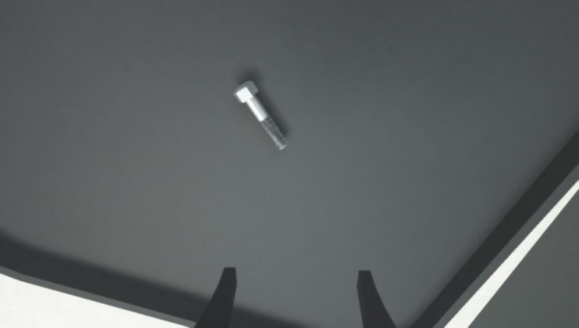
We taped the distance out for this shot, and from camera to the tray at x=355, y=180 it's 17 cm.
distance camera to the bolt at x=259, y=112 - 14.8 cm
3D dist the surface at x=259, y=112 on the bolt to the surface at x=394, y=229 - 8.9 cm
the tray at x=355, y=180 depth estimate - 17 cm
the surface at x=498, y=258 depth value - 17.5 cm
